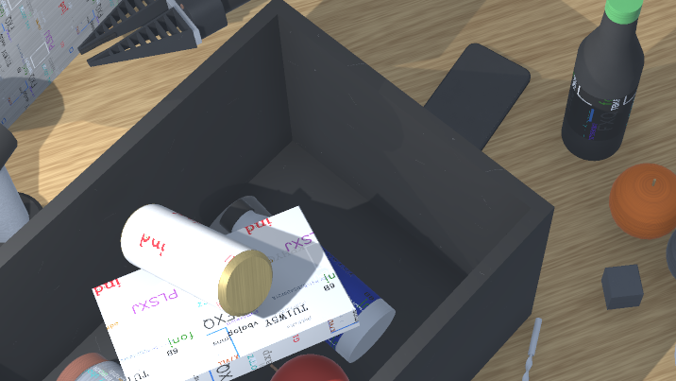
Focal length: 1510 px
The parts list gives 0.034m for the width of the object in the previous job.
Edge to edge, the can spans 0.052m.
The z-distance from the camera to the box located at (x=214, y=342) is 1.176m.
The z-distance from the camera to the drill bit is 1.364m.
